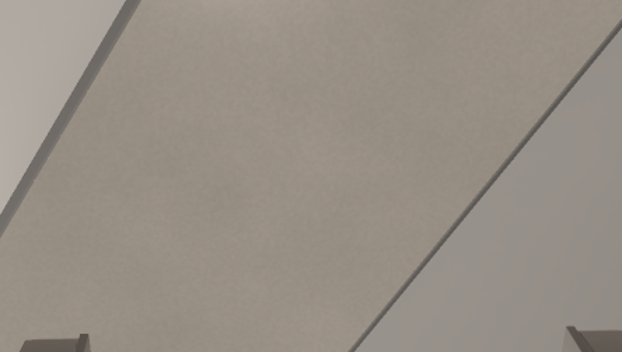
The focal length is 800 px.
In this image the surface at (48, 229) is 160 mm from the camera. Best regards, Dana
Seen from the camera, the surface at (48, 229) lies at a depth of 160 mm.
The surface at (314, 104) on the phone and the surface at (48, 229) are 60 mm apart.
